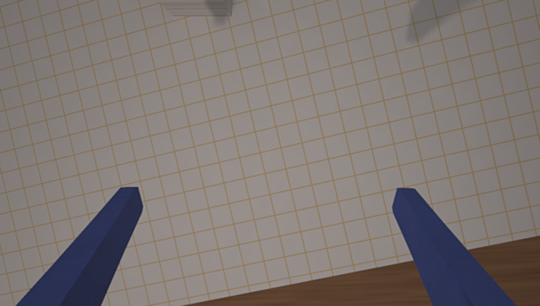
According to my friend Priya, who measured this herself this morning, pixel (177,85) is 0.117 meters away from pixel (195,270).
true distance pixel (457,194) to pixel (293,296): 0.117 meters.
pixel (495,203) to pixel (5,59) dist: 0.319 meters.
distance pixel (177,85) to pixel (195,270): 0.117 meters.
